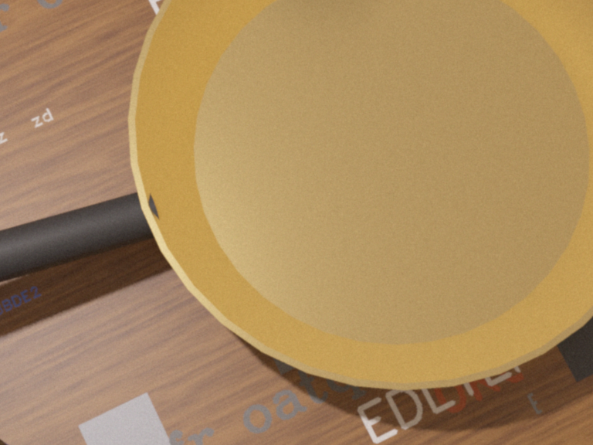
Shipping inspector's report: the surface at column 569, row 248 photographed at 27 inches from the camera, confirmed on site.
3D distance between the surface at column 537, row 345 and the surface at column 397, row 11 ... 7 inches
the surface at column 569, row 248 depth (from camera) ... 27 inches
